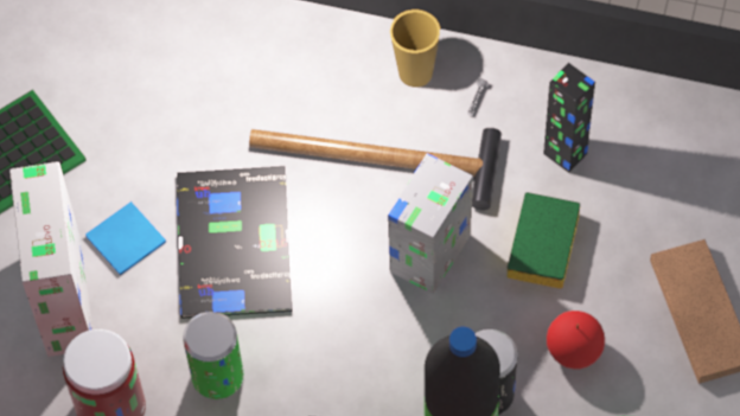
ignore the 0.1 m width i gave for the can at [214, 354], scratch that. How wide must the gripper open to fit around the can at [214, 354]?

About 0.06 m

